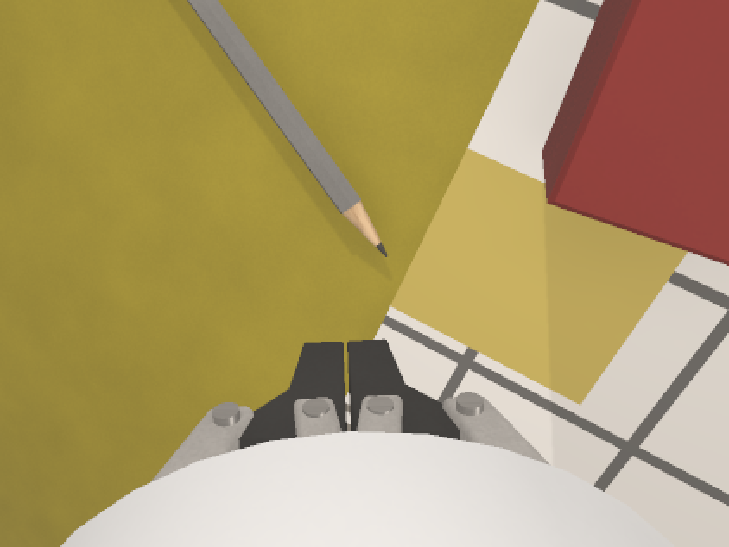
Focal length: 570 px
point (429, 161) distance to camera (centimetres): 15
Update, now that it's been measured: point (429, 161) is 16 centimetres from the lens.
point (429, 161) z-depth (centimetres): 16
